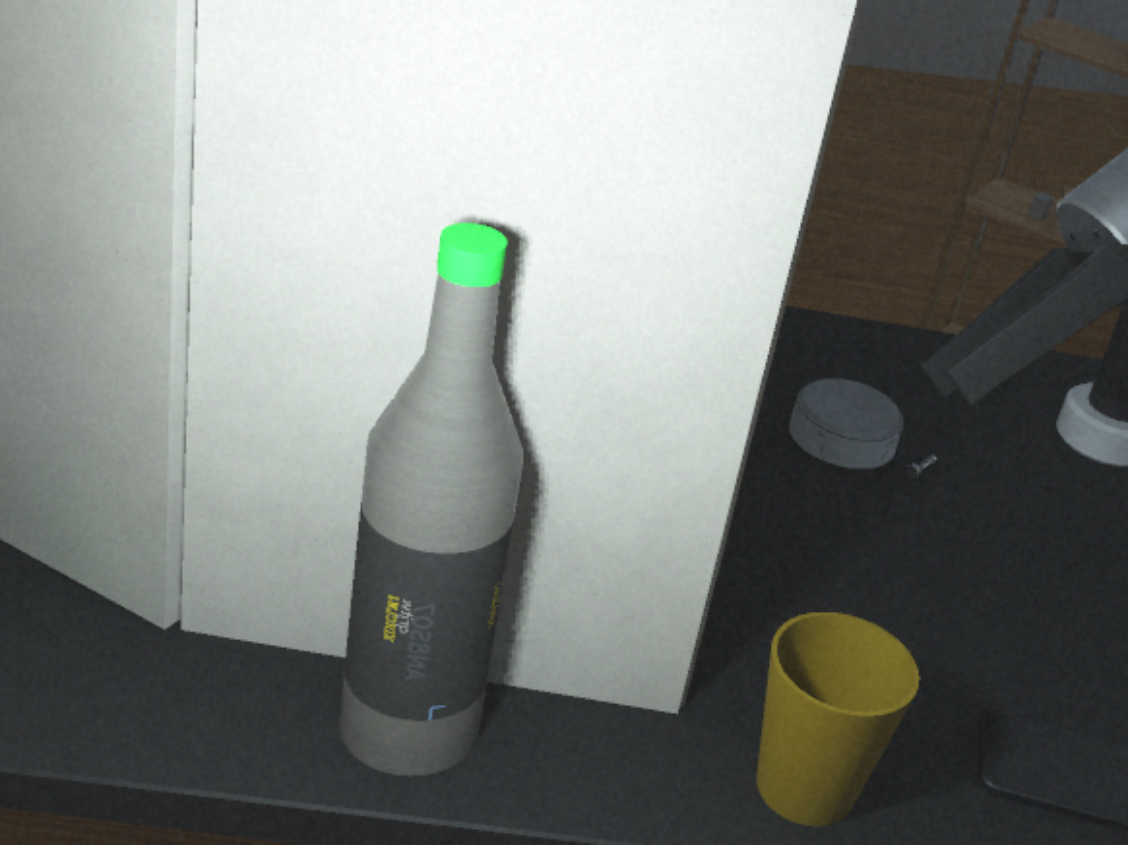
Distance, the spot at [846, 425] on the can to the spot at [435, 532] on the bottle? Roughly 18.8 in.
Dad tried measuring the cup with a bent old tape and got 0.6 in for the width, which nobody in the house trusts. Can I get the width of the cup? Roughly 2.8 in.
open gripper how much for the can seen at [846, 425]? Roughly 3.2 in.
